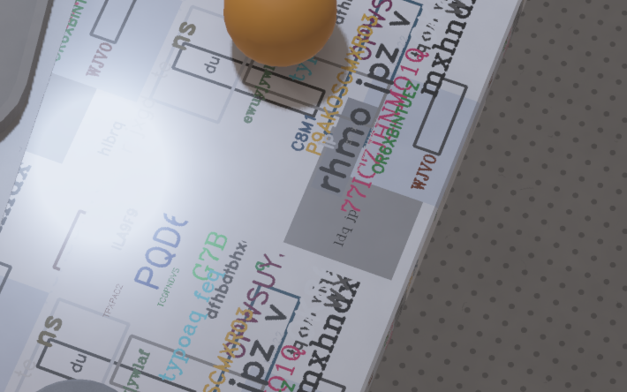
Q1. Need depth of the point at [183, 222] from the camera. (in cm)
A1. Around 177 centimeters

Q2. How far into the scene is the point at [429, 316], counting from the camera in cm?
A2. Around 256 centimeters

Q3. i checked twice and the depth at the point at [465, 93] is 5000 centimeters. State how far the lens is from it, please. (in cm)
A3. That 5000 centimeters doesn't fit this picture. I'd estimate 181 centimeters.

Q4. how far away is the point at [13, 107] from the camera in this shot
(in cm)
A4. Around 178 centimeters

